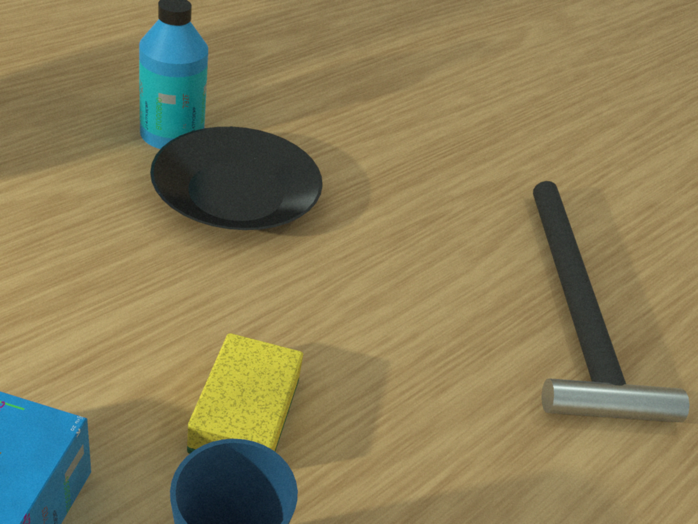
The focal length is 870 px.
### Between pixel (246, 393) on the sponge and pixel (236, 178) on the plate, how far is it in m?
Around 0.288 m

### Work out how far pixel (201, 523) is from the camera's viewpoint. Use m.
Around 0.531 m

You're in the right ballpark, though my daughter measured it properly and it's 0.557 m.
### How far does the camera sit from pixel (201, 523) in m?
0.557 m

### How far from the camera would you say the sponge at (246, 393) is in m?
Around 0.636 m

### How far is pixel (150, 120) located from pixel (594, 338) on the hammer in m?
Around 0.482 m

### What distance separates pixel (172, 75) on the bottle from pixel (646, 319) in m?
Around 0.509 m

